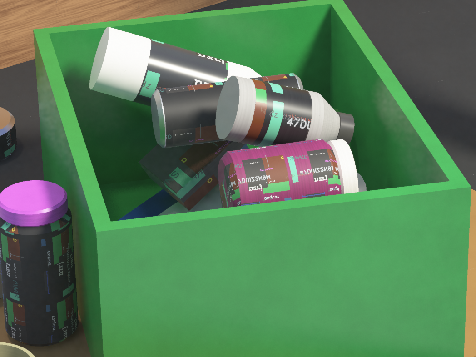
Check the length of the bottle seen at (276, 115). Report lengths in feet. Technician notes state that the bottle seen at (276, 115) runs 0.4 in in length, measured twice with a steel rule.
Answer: 0.4 in can't be right. It looks like about 0.4ft.
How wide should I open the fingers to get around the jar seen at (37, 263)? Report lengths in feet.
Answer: About 0.2ft
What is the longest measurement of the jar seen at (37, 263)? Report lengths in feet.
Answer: About 0.5ft
